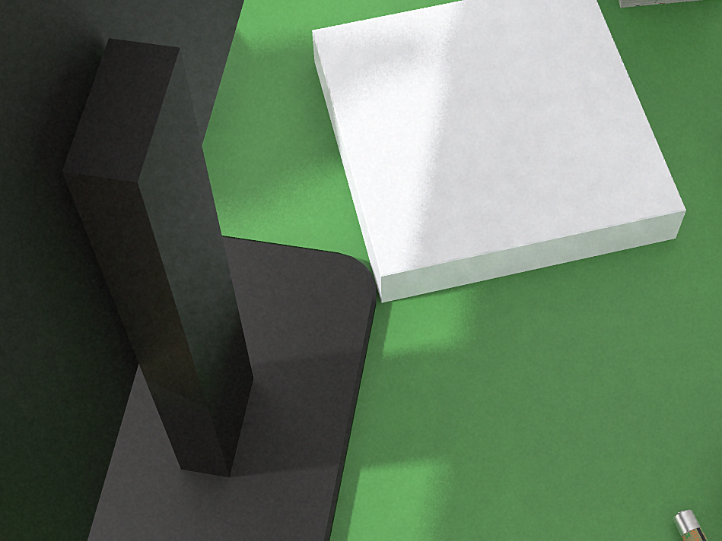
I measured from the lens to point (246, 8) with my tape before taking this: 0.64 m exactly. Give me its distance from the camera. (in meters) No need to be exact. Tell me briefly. The depth is 0.64 m.
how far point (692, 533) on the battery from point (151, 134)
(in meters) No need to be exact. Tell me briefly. 0.28 m
